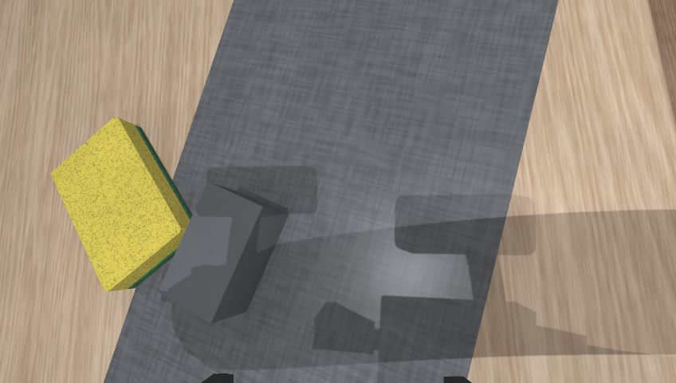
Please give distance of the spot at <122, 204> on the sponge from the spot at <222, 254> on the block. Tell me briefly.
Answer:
Around 10.3 centimetres, point to point.
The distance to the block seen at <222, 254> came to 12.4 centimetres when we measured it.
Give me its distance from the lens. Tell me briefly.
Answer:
Using the given value, 12.4 centimetres.
